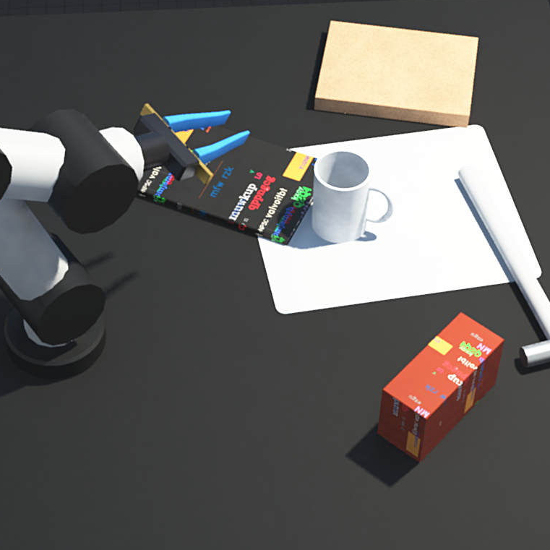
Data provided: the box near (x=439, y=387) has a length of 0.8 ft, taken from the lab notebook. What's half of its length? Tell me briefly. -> That would be 0.4 ft.
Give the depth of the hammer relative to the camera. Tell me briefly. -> The camera depth at the hammer is 9.2 ft.
